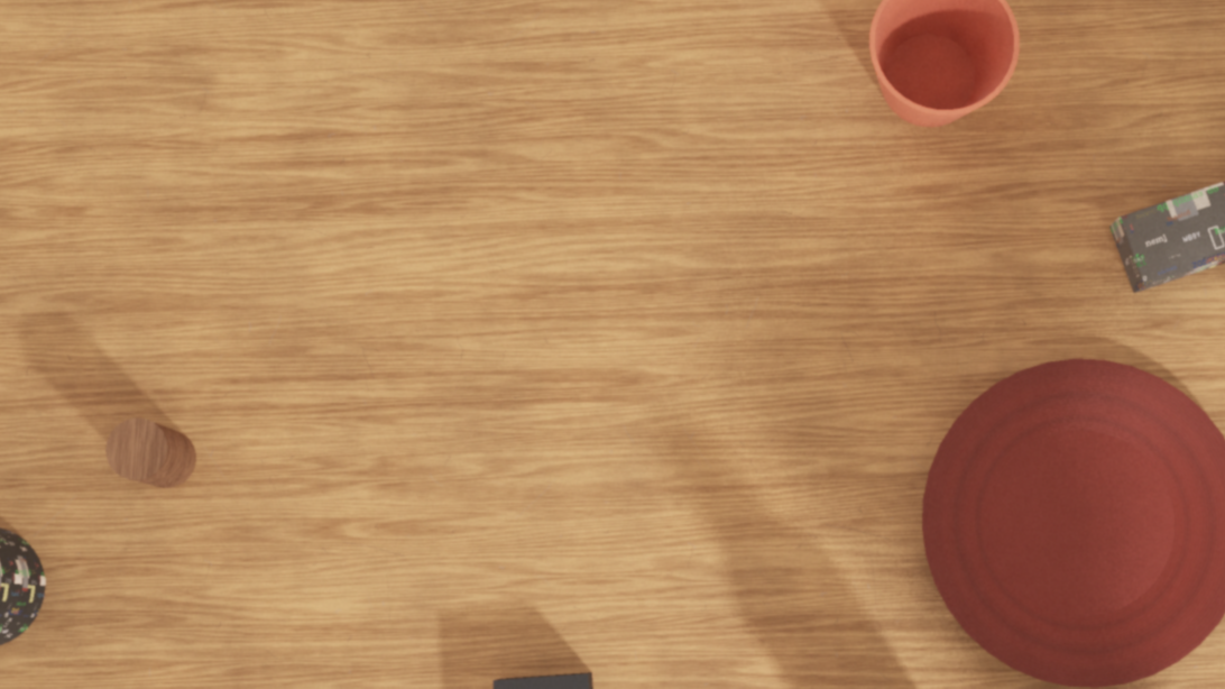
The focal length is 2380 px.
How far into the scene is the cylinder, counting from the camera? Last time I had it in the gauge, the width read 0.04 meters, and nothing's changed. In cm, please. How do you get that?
True span ≈ 4.0 cm, as given
Endpoints: (141, 482), (160, 425)
Apparent span = √((160 − 141)² + (482 − 425)²) = 60 px
Distance = focal length × true span / apparent span = 2380 × 4.0 / 60 = 158.7 cm
